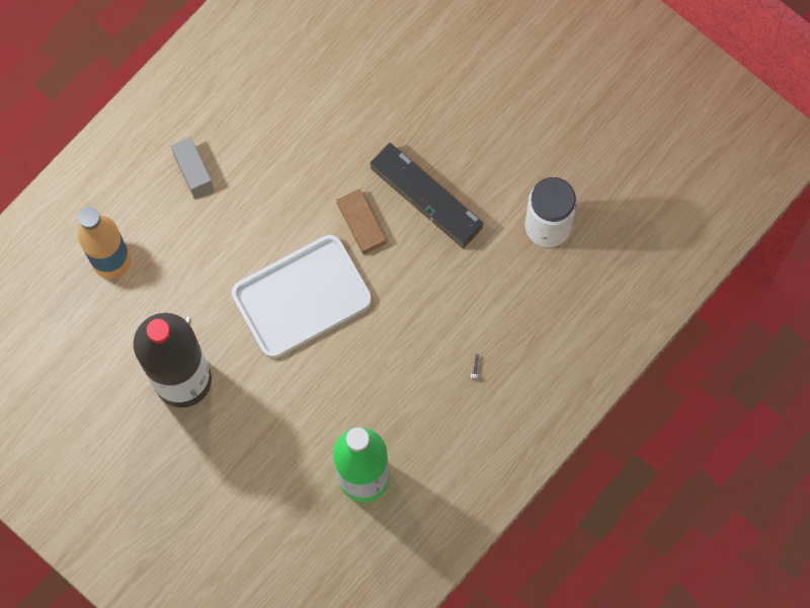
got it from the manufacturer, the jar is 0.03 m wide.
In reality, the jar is 0.03 m wide.
